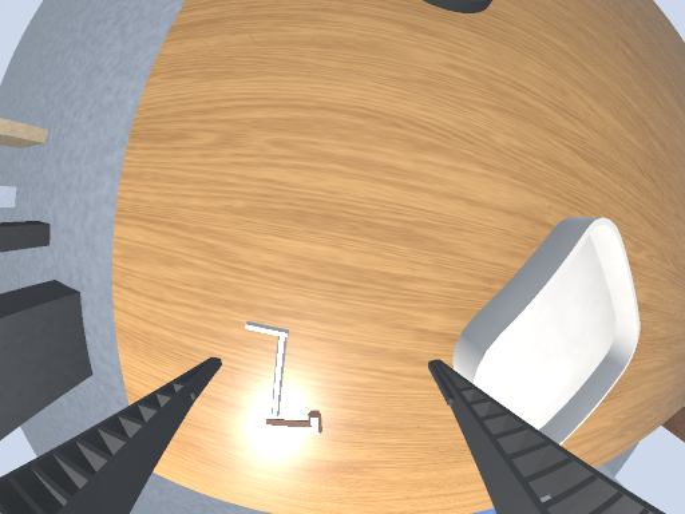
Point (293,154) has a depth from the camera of 0.146 m.
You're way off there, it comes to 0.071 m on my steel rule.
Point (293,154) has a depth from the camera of 0.071 m.
